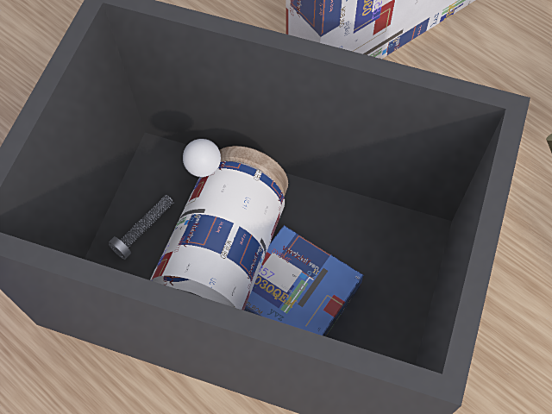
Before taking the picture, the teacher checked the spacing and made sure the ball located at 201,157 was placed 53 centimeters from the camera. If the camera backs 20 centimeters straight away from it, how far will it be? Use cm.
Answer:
73 centimeters
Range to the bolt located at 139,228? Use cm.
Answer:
about 59.6 centimeters
